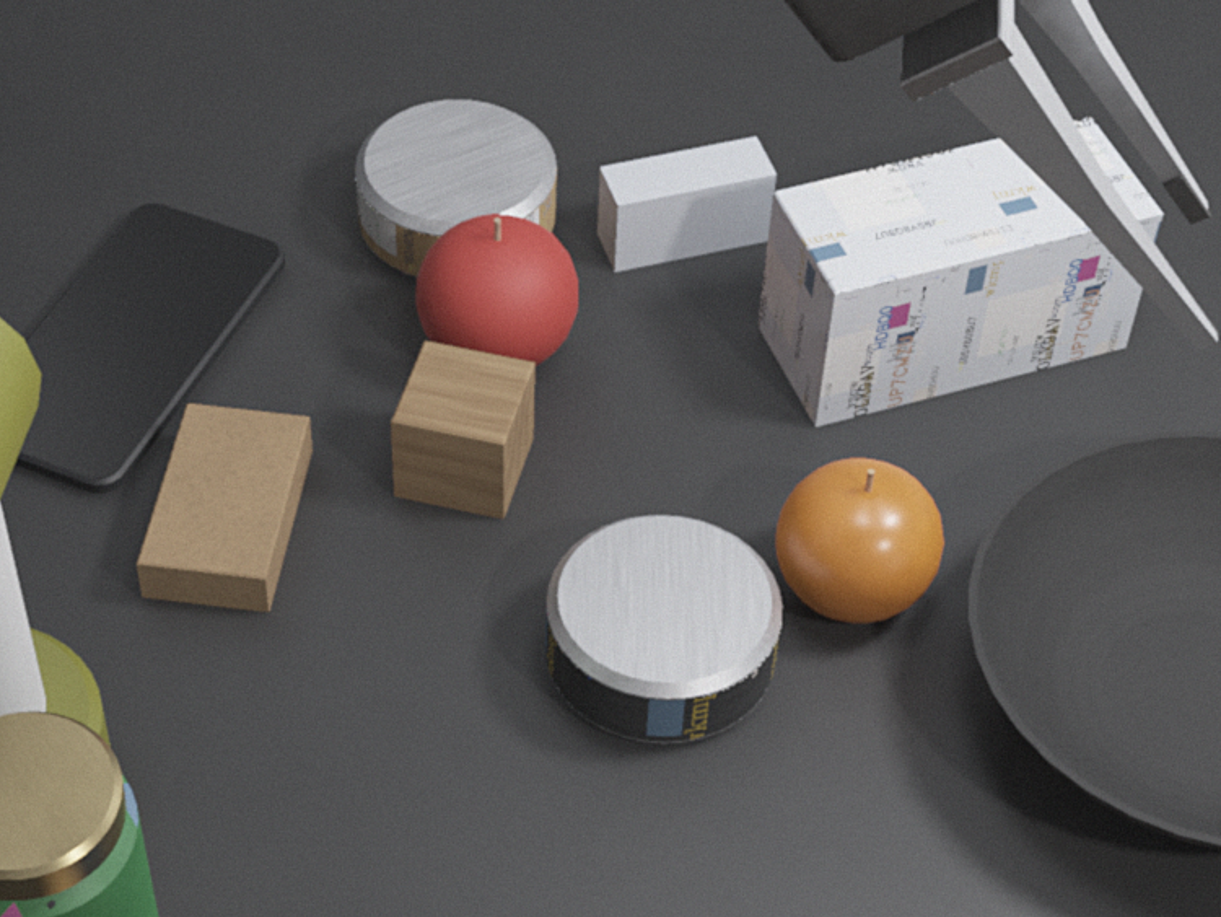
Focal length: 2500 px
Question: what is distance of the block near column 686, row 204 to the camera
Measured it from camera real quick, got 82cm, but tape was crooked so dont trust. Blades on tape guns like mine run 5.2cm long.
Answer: 103.8cm

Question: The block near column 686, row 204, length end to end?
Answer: 7.5cm

